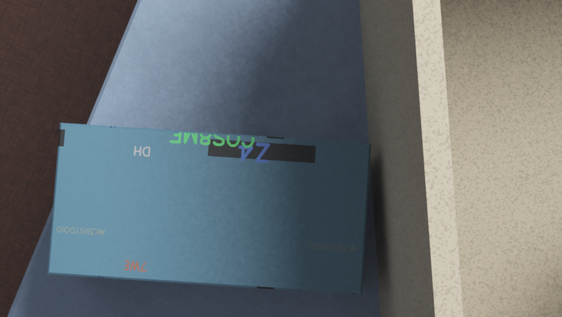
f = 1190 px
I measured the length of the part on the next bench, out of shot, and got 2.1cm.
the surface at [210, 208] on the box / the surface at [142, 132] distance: 4.3cm
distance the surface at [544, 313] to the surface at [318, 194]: 14.2cm
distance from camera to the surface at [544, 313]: 57cm
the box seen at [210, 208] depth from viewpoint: 50.2cm
